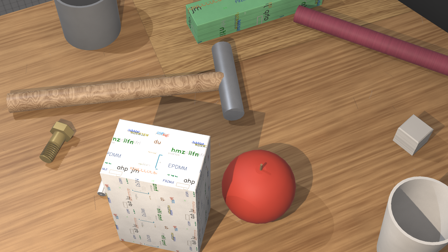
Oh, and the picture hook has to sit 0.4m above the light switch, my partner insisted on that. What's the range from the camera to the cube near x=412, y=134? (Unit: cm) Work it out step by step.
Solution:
True size ≈ 3.6 cm
Edge pixels: (401, 125), (424, 143)
Size in the image = √((424 − 401)² + (143 − 125)²) = 29 px
Focal length ≈ 630 px
Depth = focal length × true size ÷ size in the image = 630 × 3.6 ÷ 29 = 78.2 cm
